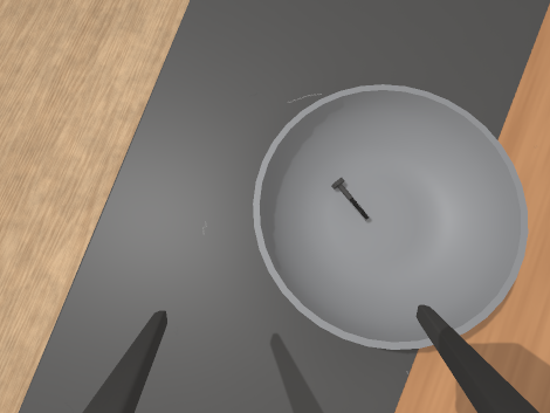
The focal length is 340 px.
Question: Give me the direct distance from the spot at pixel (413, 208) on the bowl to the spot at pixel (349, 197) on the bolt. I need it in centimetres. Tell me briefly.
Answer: Close to 3.5cm.

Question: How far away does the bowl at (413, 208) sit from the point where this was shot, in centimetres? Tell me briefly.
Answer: It's roughly 18cm from the lens.

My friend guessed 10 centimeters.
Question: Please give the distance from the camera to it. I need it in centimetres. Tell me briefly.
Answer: The depth is 18cm.

